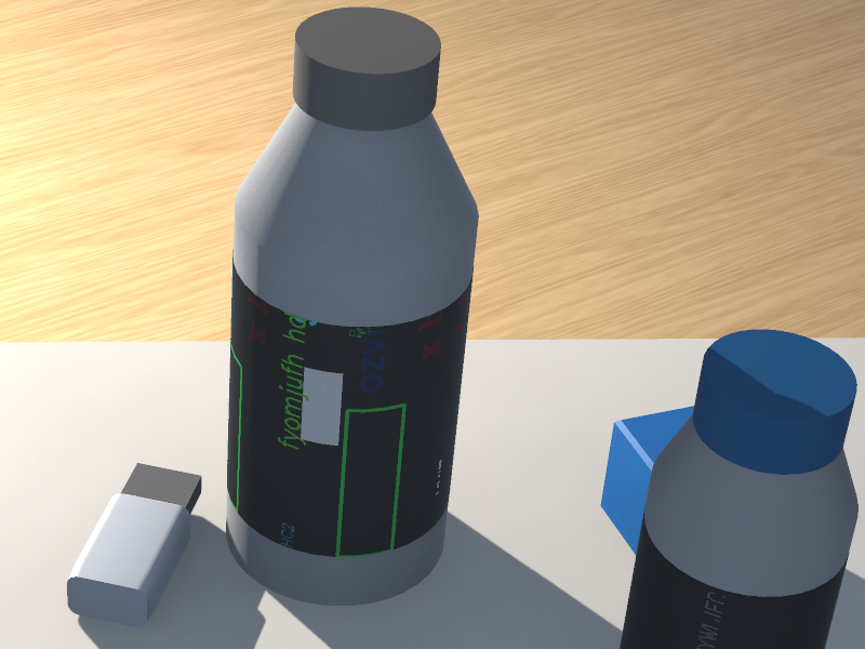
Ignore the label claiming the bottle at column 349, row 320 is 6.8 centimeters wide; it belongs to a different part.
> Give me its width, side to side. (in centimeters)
5.1 centimeters.
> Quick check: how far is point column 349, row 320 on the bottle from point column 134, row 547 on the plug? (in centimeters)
8.2 centimeters.
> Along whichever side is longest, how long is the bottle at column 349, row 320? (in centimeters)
13.8 centimeters.
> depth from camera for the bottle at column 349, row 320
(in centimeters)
42.6 centimeters.
